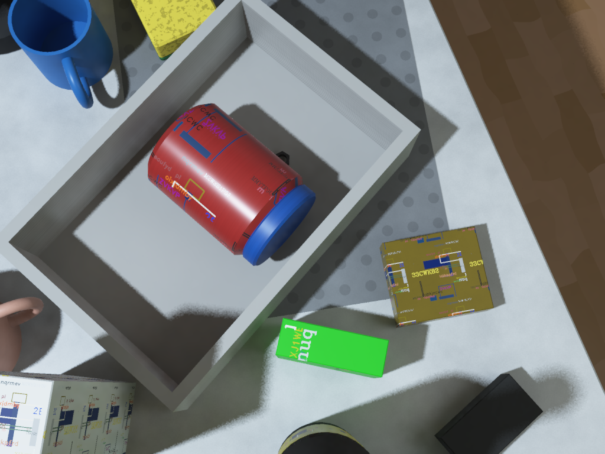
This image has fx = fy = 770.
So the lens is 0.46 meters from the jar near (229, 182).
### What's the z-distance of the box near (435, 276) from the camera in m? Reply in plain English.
The depth is 0.497 meters.

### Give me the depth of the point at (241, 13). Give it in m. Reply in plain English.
0.511 meters from the camera.

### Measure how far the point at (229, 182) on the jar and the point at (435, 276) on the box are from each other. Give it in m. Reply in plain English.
0.147 meters

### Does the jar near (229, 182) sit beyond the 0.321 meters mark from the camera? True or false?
true

